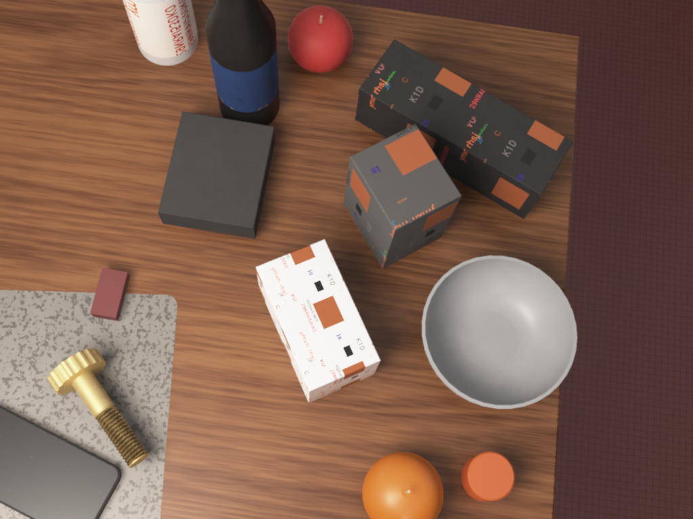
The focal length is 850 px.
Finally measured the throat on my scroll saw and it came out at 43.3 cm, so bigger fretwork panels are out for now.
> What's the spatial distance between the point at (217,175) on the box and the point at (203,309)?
around 12.6 cm
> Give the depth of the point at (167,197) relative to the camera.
around 78.2 cm
